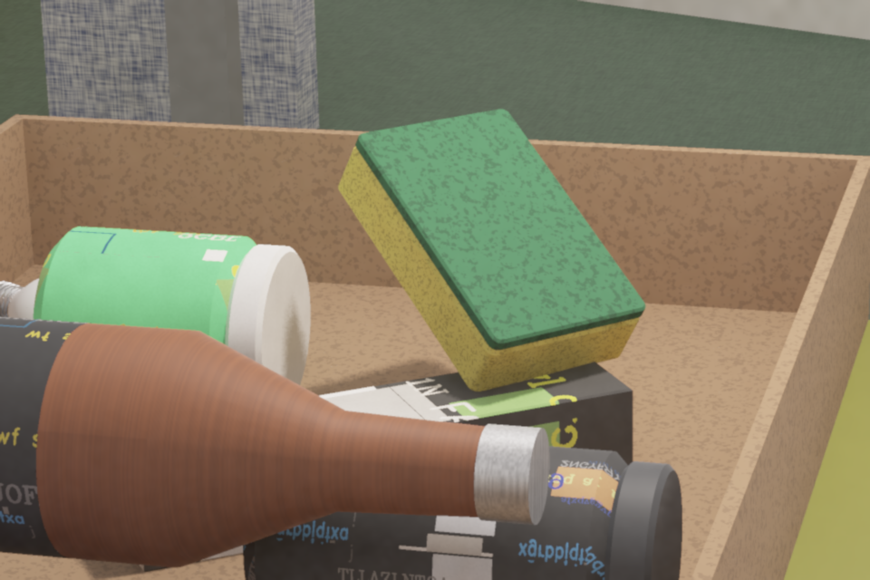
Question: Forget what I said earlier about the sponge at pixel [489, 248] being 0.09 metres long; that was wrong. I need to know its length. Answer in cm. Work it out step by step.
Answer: Depth: about 106.6 cm
Endpoints: (411, 124), (571, 367)
Apparent span = sqrt((571 - 411)^2 + (367 - 124)^2) = 291 px
Focal length: about 2750 px
True span = depth * apparent span / focal length = 106.6 * 291 / 2750 = 11.3 cm
